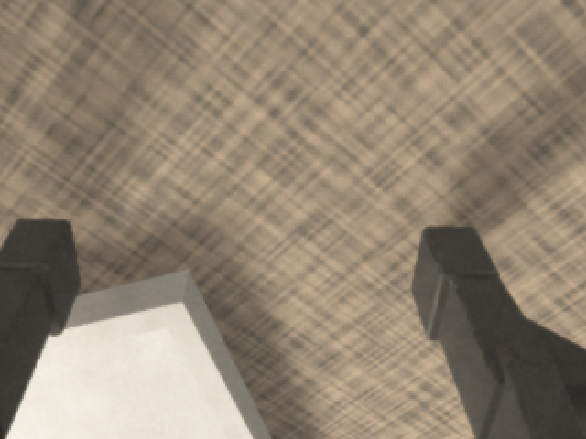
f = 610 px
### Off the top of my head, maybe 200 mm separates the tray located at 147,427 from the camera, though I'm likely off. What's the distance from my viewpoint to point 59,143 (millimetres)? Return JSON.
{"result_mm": 113}

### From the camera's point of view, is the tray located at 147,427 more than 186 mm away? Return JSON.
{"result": false}

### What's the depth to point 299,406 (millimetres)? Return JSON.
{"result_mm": 157}

